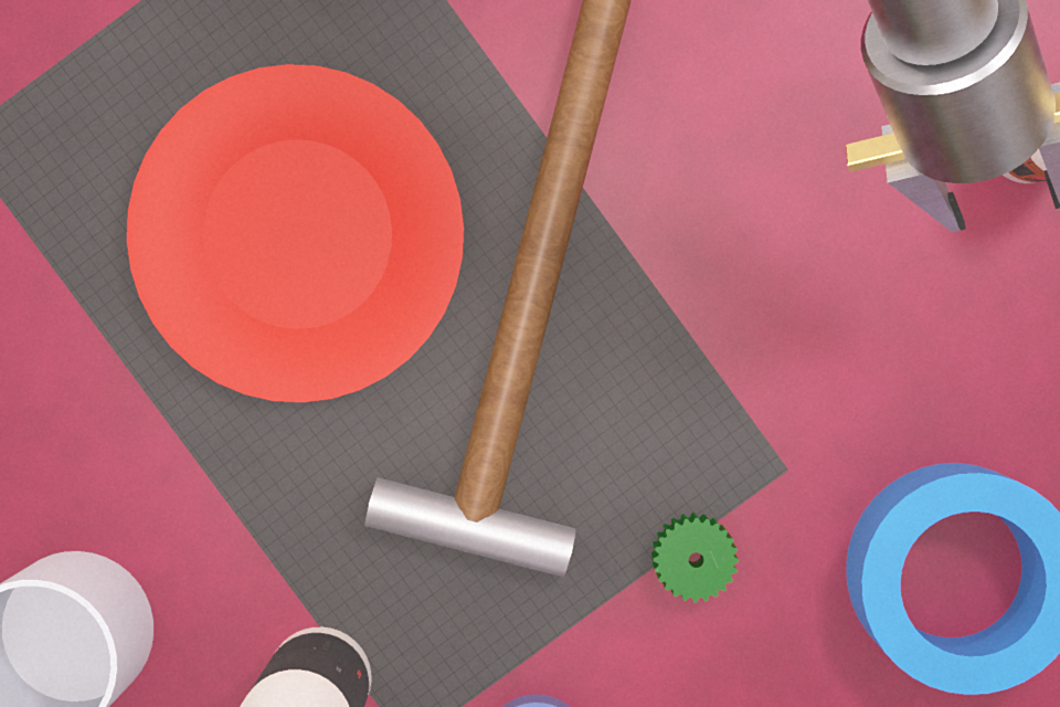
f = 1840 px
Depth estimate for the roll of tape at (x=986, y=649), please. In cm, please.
About 97cm

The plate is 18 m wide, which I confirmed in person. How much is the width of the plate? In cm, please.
It looks closer to 17.9cm, so I'd double-check that 18 m.

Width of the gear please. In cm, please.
About 4.4cm

